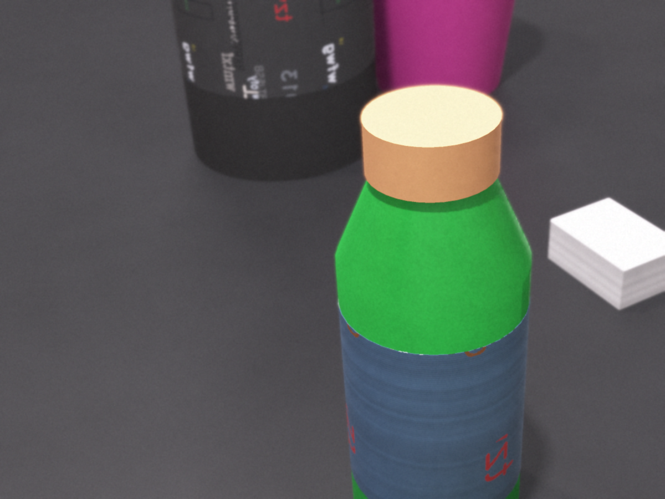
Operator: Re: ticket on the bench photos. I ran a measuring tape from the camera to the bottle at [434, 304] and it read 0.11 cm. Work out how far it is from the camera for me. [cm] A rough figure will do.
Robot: Roughly 21 cm. The 0.11 cm figure must have the wrong number or unit.
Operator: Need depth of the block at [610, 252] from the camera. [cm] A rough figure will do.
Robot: 34 cm
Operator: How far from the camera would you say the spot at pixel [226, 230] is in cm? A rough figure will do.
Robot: 40 cm
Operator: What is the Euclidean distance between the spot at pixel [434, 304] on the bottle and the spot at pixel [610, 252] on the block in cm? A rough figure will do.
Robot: 15 cm
